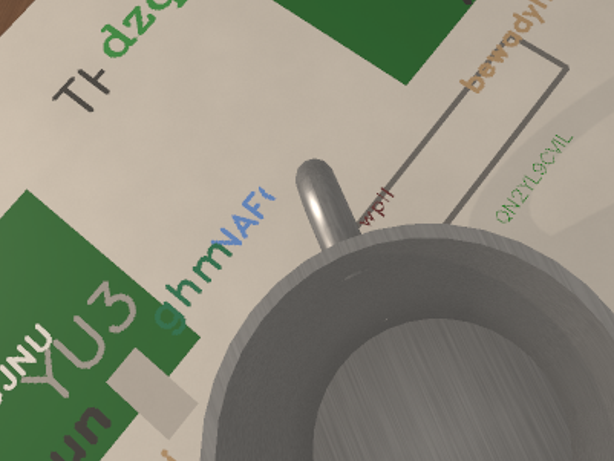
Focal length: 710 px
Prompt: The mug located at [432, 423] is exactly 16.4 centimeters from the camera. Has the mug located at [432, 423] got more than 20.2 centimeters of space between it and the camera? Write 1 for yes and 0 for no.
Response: 0

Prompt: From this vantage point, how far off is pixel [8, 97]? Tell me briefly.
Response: That's 21.8 centimeters.

